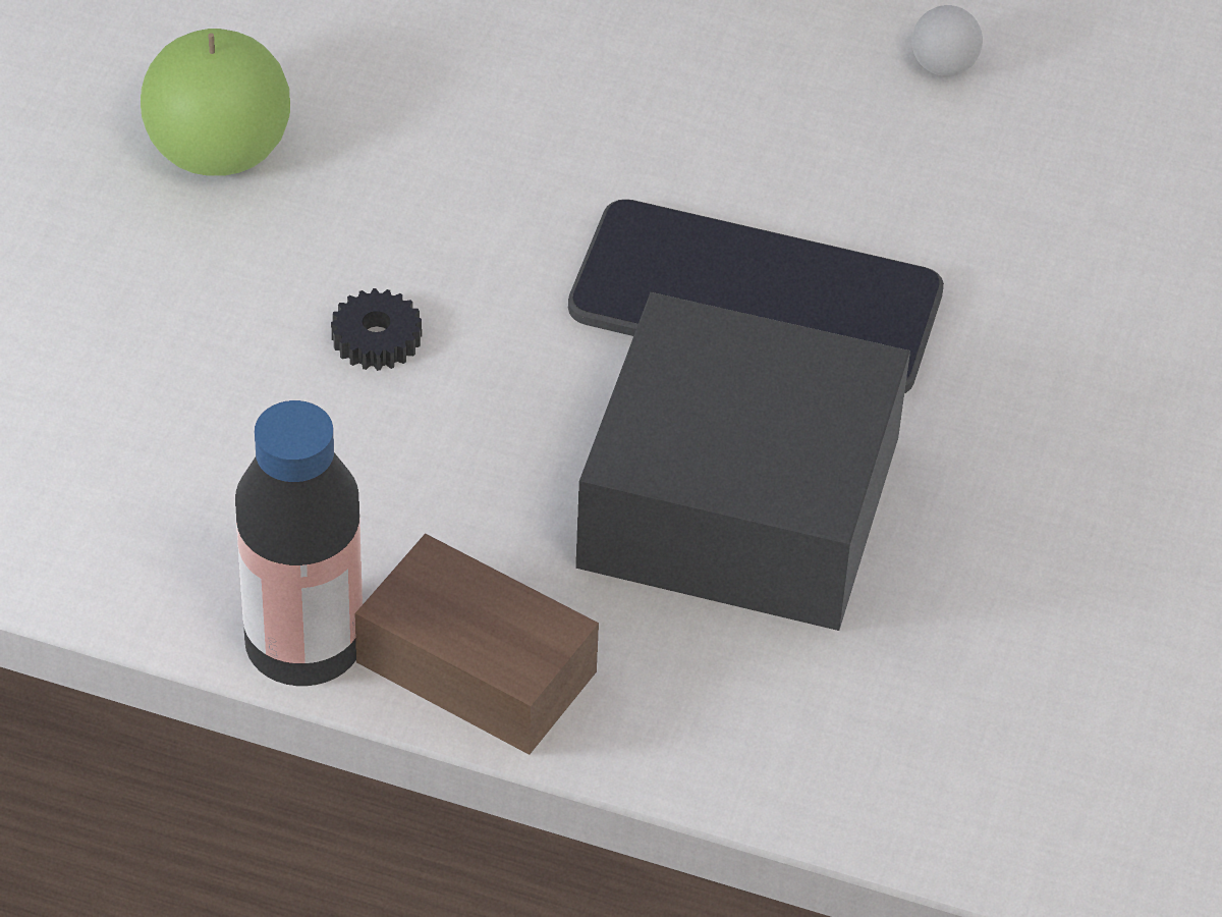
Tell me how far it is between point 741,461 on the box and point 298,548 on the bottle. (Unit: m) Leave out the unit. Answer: 0.19
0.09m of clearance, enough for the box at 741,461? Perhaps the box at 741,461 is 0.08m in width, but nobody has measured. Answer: Nope.
